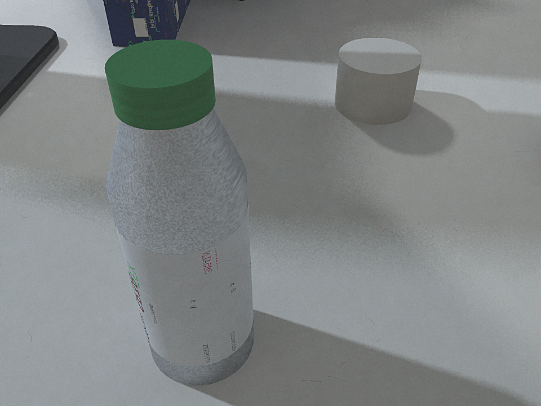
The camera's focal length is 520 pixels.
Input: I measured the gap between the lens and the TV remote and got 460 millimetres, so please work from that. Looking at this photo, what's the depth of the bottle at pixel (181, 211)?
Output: 156 millimetres
